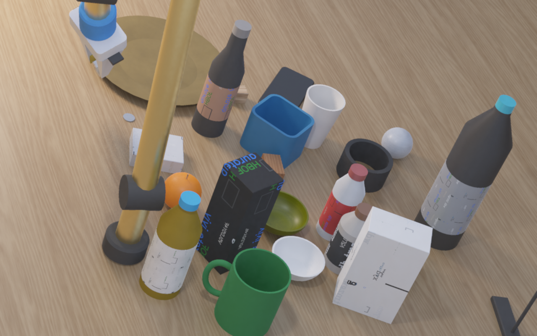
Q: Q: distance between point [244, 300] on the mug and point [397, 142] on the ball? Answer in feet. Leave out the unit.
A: 1.9
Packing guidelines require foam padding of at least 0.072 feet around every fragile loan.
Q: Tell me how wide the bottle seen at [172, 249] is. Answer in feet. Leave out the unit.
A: 0.2
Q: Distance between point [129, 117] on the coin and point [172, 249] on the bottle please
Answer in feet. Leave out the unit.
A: 1.4
